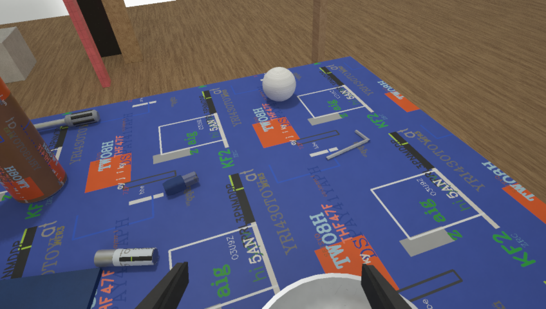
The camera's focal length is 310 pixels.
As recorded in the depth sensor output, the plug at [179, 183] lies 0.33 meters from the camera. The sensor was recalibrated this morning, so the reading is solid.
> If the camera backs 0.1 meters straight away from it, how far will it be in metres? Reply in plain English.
It works out to 0.43 meters.
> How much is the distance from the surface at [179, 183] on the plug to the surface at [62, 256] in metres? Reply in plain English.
I get 0.122 meters.
